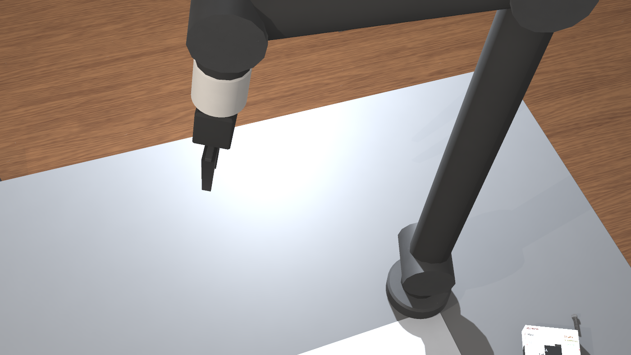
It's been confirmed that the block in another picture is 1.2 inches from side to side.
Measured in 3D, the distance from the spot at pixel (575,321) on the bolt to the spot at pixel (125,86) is 71.9 inches.
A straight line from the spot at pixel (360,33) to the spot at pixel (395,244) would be 61.3 inches long.
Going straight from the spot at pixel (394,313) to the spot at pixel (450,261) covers 6.5 inches.
